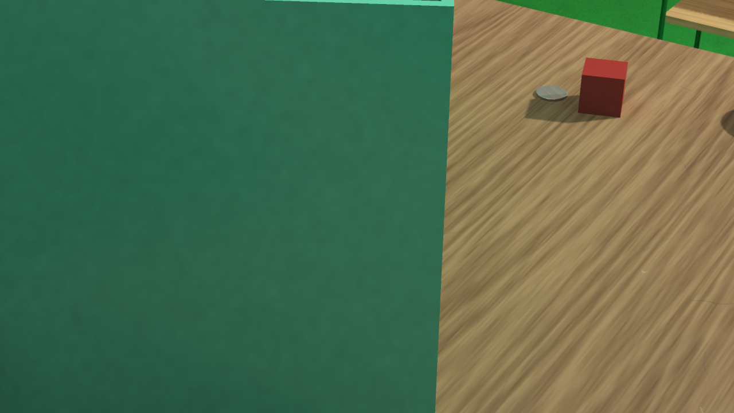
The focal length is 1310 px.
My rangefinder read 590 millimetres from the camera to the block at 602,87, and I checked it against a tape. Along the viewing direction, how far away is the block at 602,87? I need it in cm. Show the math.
Distance from the camera = 59.0 cm (from the question)
So the depth is 59.0 cm.
